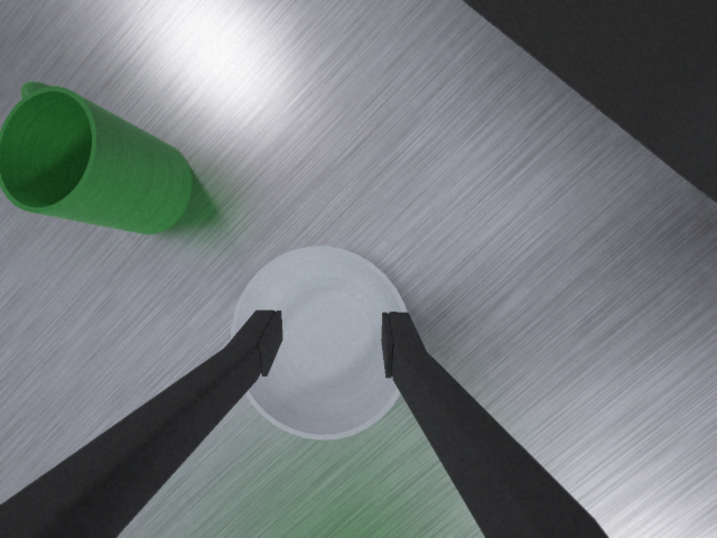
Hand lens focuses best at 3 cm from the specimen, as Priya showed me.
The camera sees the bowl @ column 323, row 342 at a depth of 22.8 cm.
